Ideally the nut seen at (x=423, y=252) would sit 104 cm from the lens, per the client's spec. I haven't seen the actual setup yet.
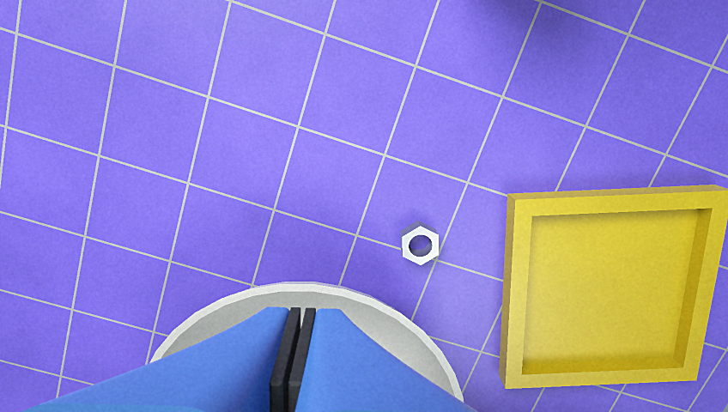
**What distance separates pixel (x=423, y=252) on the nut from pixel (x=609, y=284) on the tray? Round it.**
9 cm

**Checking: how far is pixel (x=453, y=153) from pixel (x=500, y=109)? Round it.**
3 cm

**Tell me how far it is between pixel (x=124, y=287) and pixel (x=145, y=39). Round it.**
11 cm

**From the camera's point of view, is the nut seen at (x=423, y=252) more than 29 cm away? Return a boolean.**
false

